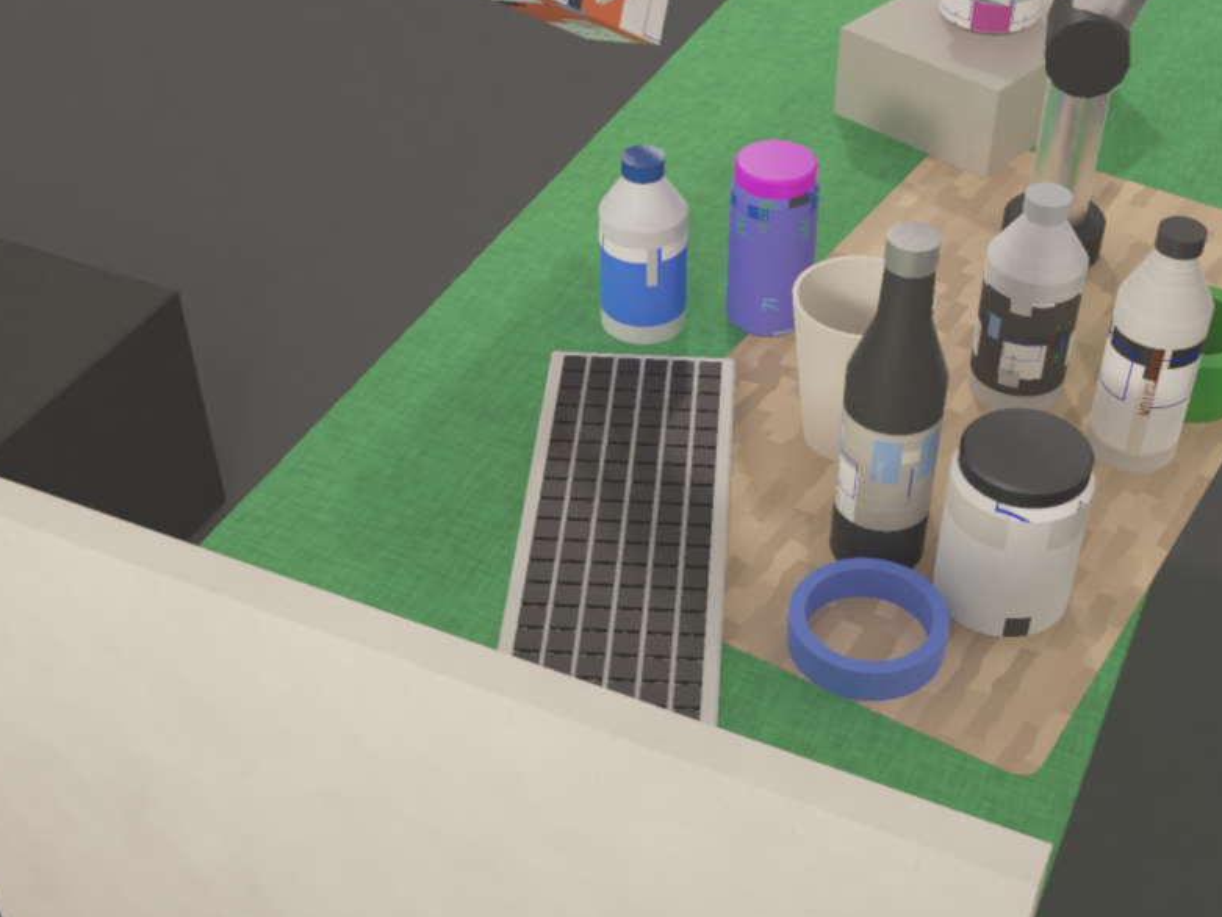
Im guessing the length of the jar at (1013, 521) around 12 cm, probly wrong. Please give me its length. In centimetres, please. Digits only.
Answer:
13.5
